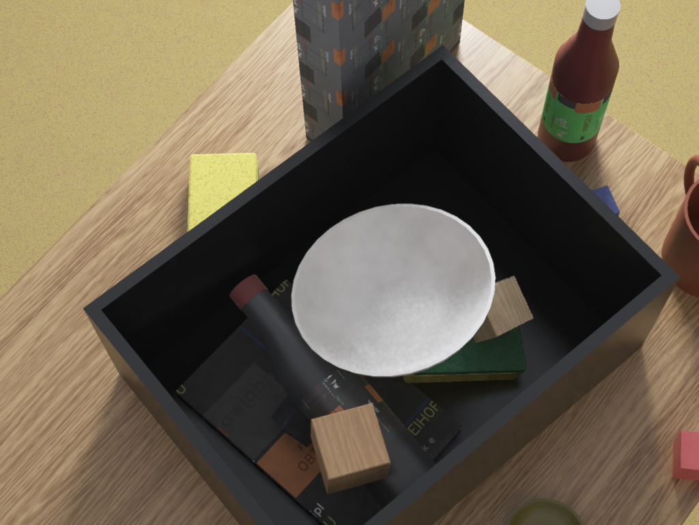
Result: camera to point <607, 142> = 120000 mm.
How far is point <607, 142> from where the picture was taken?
That 120000 mm doesn't fit this picture. I'd estimate 1328 mm.
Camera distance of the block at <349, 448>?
1030 mm.
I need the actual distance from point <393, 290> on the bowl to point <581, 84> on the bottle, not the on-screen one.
258 mm.
